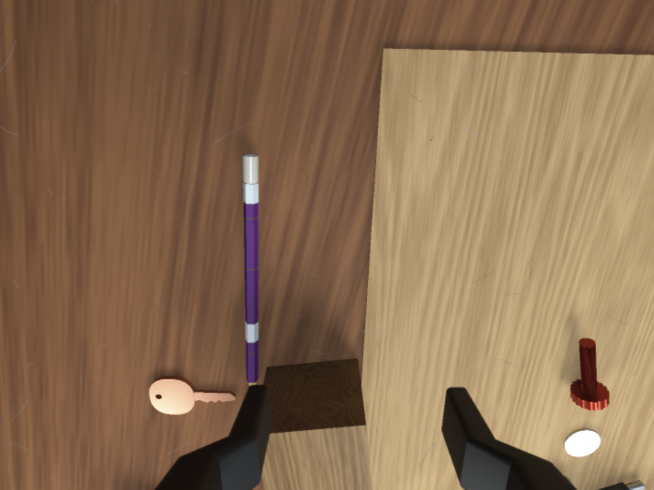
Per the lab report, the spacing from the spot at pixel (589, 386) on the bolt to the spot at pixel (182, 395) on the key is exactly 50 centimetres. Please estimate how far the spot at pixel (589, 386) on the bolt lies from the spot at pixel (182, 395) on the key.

50 centimetres

